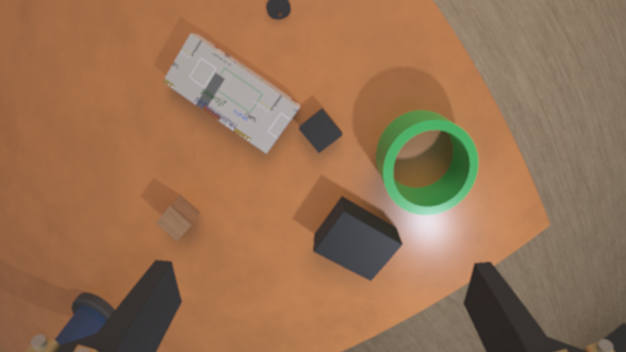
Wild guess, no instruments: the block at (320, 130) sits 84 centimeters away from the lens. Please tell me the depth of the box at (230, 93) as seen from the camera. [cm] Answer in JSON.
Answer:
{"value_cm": 31.6}
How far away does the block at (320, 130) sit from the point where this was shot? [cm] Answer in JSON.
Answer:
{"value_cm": 33.2}
